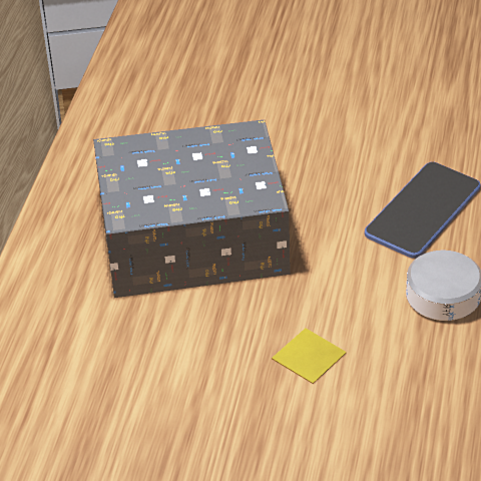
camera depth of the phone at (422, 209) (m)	1.9
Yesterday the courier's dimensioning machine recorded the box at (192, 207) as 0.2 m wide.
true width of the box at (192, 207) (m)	0.2
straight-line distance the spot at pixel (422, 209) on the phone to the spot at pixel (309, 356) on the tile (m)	0.3
